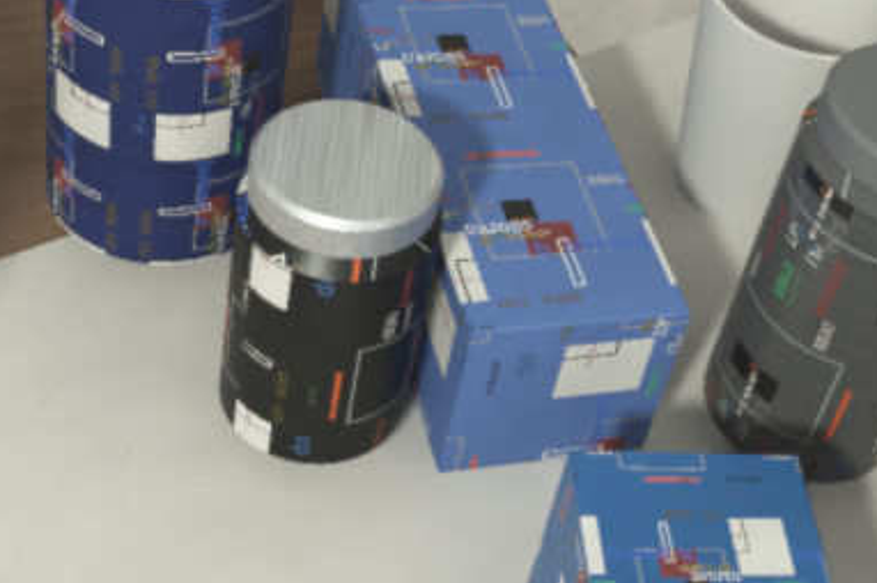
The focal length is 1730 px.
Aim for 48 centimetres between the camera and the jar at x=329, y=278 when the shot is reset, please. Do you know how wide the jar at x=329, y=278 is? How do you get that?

Depth ≈ 51.6 cm
Opposite edges: (231, 271), (427, 292)
Size in the image = √((427 − 231)² + (292 − 271)²) = 197 px
Real size = depth × size in the image ÷ focal length = 51.6 × 197 ÷ 1730 = 5.9 cm
